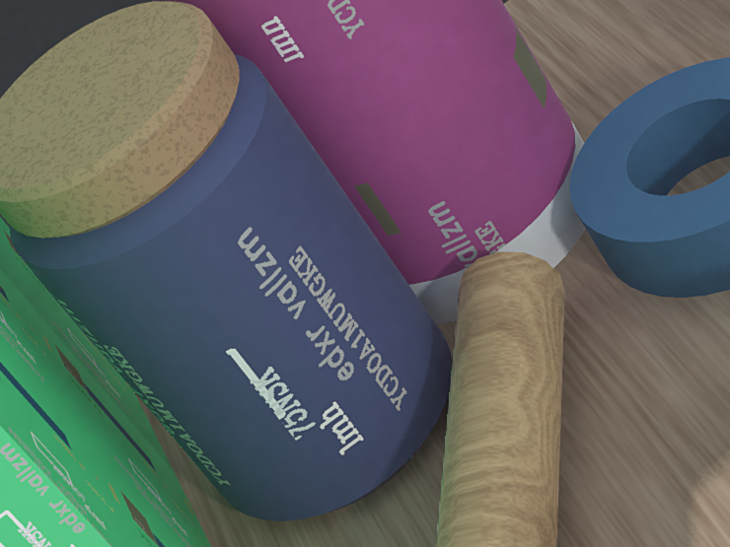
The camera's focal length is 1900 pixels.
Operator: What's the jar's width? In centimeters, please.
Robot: Looks like 6.5 cm.
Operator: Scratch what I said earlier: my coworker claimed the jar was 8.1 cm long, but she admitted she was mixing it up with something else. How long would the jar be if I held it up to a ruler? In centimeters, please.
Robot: About 12.6 cm, I think.
